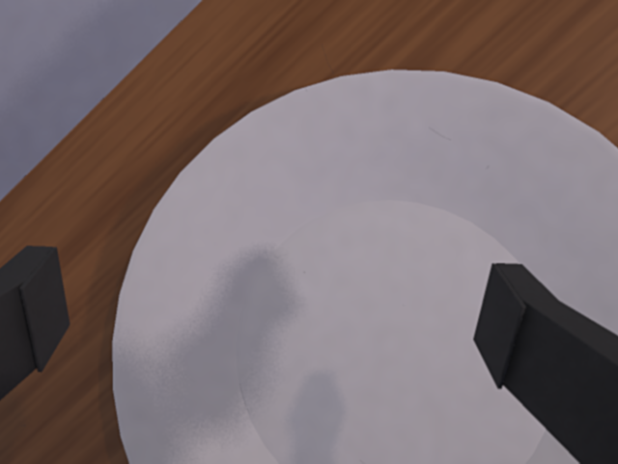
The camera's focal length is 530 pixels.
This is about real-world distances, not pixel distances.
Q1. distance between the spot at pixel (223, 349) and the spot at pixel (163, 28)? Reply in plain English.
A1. Going straight from the spot at pixel (223, 349) to the spot at pixel (163, 28) covers 65.7 cm.

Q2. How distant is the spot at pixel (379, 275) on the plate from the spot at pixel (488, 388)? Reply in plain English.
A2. Straight-line distance, the spot at pixel (379, 275) on the plate to the spot at pixel (488, 388): 5.8 cm.

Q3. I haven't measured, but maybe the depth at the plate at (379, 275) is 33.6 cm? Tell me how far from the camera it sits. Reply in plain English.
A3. The camera is separated from the plate at (379, 275) by 21.7 cm.

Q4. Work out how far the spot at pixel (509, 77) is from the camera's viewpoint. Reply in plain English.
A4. The spot at pixel (509, 77) is at a depth of 21.9 cm.

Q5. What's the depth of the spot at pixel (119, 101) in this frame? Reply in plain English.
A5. The distance from the camera to the spot at pixel (119, 101) is 25.1 cm.

